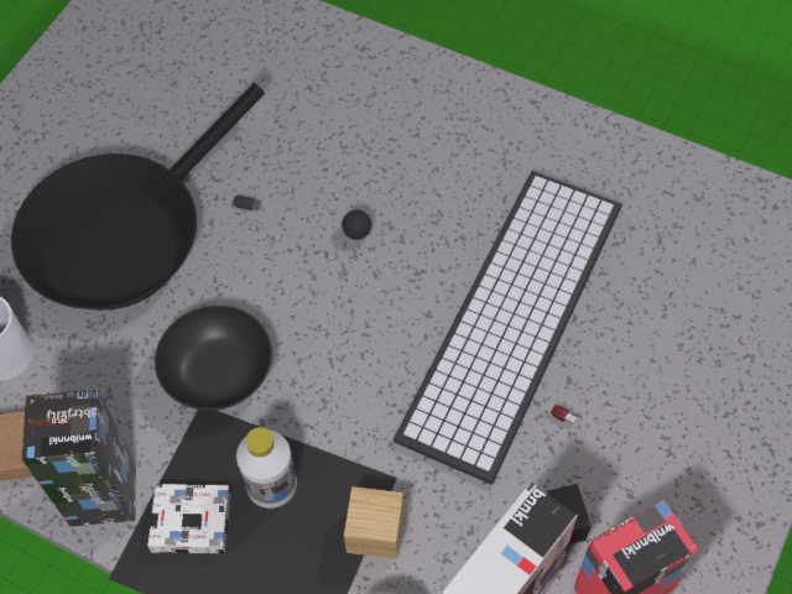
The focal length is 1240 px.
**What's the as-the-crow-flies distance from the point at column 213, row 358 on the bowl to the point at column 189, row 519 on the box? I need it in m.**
0.22

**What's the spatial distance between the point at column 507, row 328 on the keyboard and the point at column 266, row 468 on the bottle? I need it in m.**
0.37

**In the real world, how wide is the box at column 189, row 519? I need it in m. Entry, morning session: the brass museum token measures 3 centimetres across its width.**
0.09

